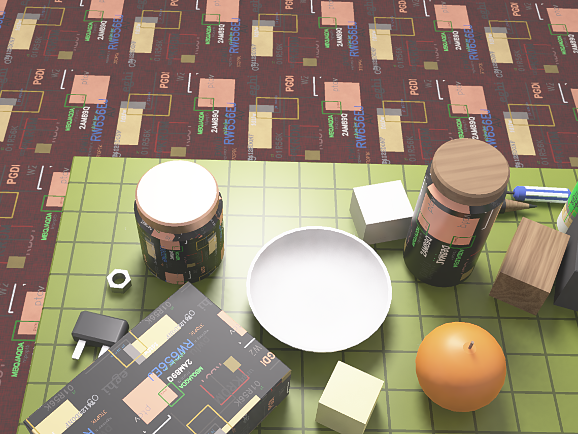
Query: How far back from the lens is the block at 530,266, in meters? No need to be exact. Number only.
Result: 0.71
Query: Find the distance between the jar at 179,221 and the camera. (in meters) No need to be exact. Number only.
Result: 0.66
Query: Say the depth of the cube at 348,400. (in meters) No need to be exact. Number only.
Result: 0.63
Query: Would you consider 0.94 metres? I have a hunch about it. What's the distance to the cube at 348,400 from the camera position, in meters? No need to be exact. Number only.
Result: 0.63
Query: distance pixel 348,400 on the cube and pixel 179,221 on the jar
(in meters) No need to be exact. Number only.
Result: 0.2
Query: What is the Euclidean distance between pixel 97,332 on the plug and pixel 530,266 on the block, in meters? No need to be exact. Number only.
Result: 0.39
